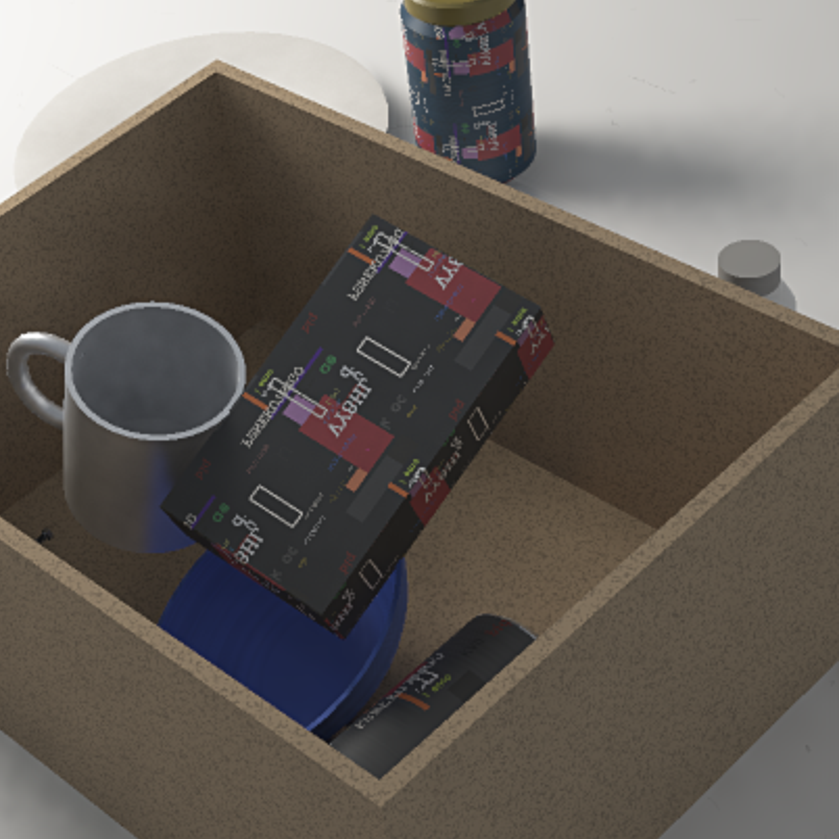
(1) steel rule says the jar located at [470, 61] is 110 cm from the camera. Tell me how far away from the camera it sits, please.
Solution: 110 cm
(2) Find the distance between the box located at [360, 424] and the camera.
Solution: 84.6 cm
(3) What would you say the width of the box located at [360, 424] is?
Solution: 8.9 cm
